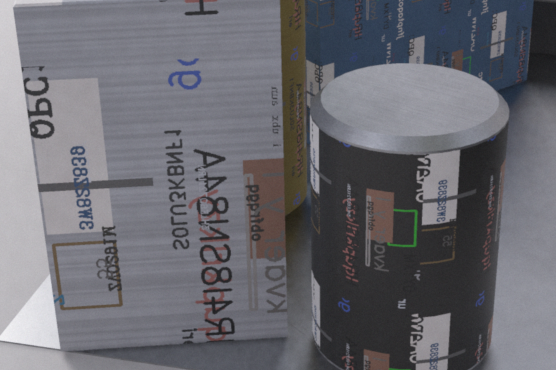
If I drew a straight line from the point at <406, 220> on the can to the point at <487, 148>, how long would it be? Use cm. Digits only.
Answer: 3.8
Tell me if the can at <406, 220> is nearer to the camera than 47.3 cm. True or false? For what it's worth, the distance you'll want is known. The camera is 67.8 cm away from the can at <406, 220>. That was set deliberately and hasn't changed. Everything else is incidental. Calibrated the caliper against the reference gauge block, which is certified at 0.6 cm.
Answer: false
